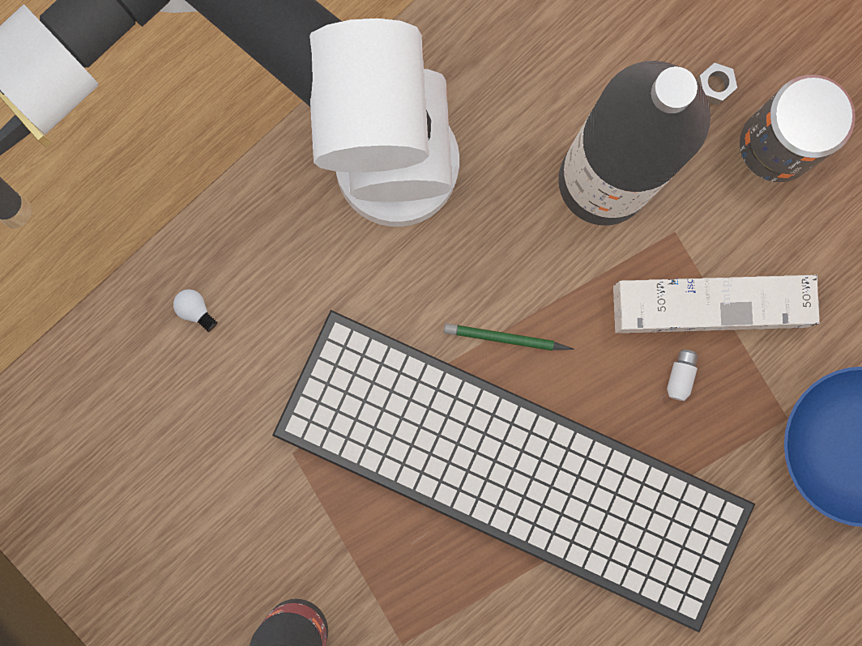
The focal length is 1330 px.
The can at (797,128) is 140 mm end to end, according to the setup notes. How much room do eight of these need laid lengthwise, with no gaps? 1120 mm
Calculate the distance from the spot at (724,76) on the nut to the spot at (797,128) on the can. ~156 mm
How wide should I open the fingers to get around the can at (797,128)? ~84 mm
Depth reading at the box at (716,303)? ~1457 mm
